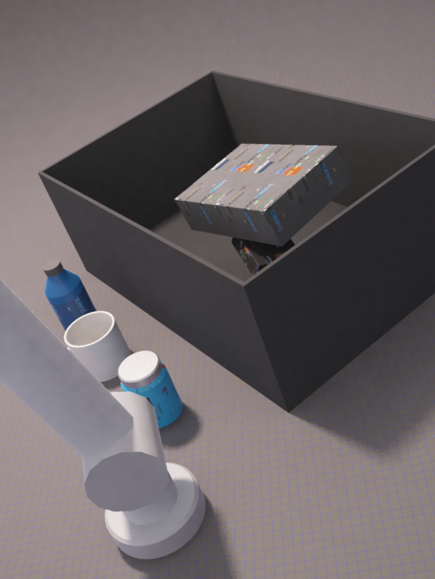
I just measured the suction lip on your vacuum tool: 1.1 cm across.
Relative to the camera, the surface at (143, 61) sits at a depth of 234.8 cm.
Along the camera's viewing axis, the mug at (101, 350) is 116.6 cm out.
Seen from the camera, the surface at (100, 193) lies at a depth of 143.1 cm.
